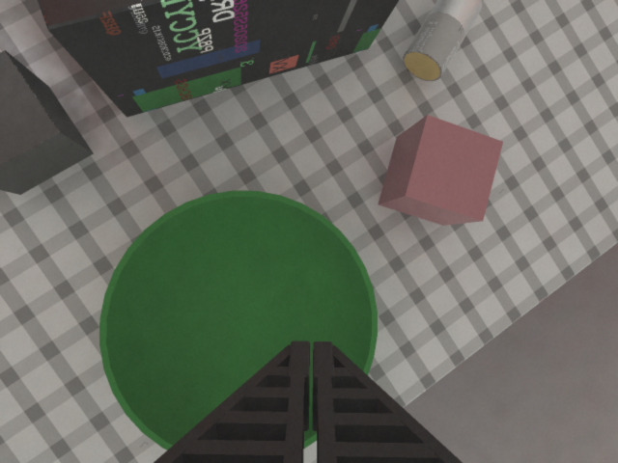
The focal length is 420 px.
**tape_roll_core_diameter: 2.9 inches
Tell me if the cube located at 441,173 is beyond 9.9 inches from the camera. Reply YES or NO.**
NO.

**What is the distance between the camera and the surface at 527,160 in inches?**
Roughly 10.8 inches.

